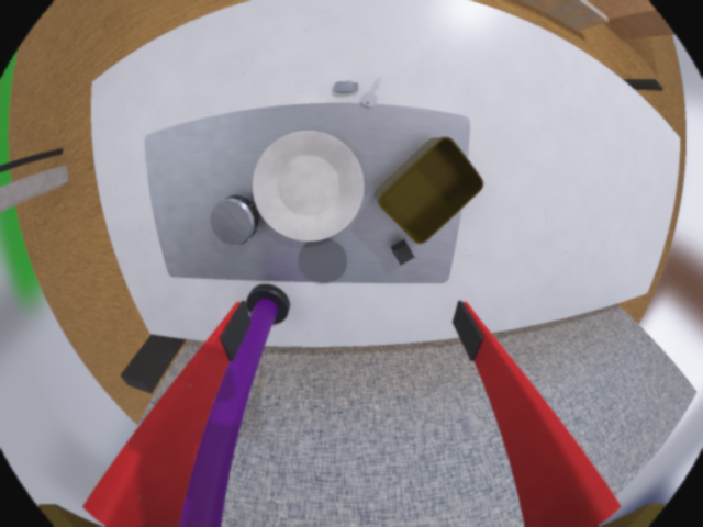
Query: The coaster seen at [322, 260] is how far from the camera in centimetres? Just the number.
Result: 43.8
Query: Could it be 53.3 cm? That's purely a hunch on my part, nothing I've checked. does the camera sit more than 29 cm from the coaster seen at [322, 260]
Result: Yes.
